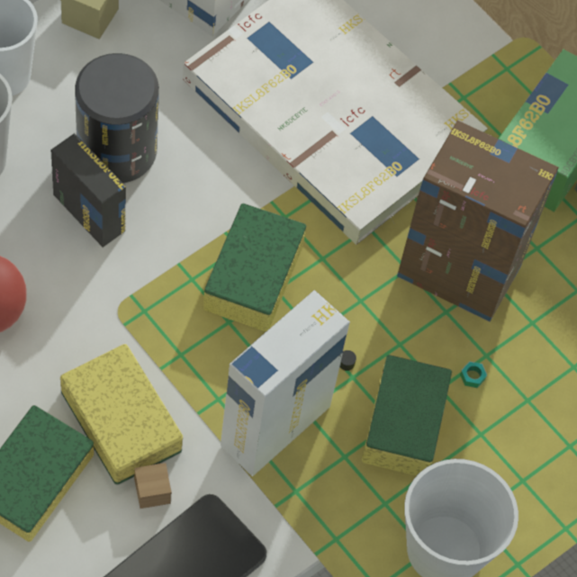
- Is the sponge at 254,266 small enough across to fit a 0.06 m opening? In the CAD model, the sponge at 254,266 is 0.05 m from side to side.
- Yes
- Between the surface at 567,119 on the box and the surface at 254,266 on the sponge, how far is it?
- Approximately 0.24 m
